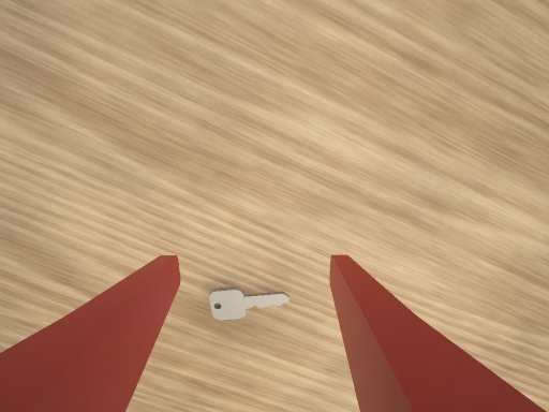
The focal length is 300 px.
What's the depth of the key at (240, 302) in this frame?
About 6.4 inches
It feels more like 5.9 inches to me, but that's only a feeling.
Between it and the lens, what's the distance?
About 6.4 inches
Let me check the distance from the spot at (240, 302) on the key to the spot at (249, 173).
About 2.8 inches
